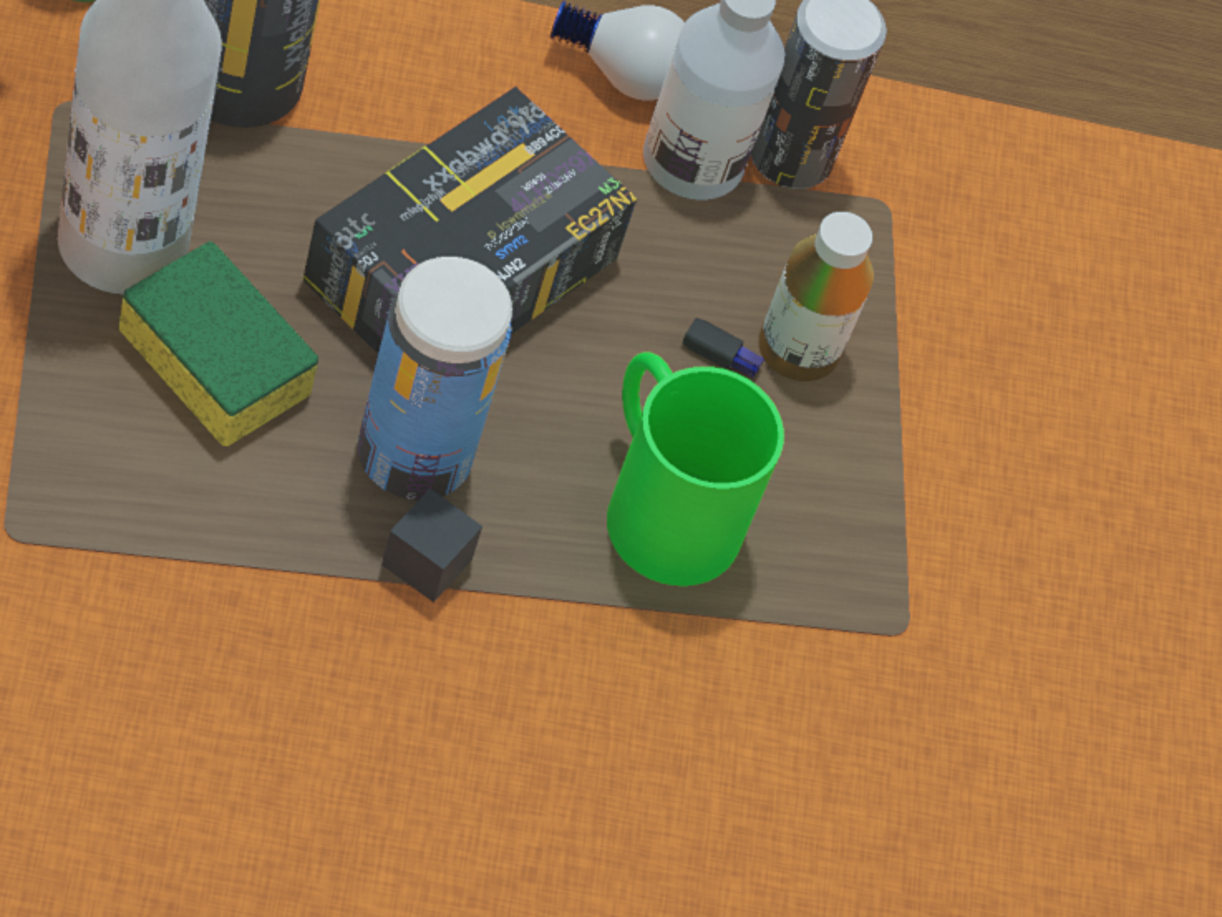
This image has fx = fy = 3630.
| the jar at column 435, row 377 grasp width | 0.06m |
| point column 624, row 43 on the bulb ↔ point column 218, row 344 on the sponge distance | 0.33m |
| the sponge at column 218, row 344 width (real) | 0.07m |
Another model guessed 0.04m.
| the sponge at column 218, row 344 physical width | 0.07m |
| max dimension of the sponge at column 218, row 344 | 0.11m |
